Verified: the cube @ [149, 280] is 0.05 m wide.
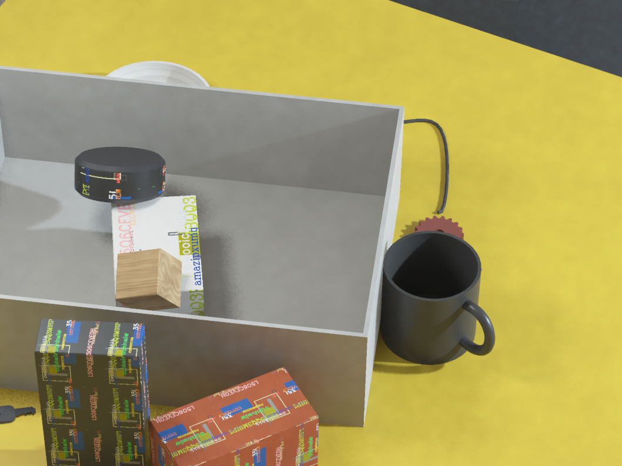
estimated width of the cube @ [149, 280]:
0.05 m
